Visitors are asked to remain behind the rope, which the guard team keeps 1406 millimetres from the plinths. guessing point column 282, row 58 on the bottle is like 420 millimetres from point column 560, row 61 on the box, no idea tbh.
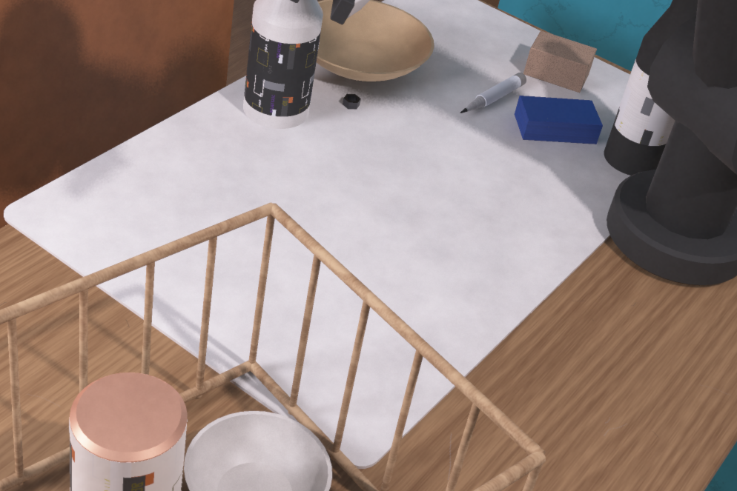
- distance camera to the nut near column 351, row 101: 1249 millimetres.
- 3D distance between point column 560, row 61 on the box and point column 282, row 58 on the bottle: 345 millimetres.
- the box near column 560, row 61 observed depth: 1331 millimetres.
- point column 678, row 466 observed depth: 955 millimetres.
